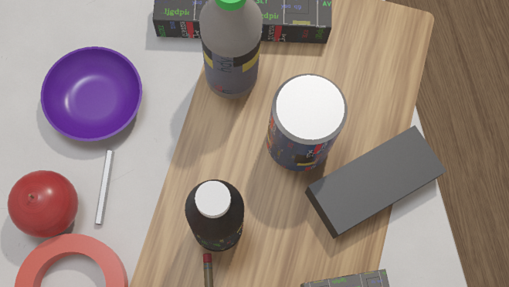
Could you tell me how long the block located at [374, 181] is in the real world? close to 0.142 metres
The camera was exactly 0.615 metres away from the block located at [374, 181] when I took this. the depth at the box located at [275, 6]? 0.66 metres from the camera.
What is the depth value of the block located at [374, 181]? 0.615 metres.
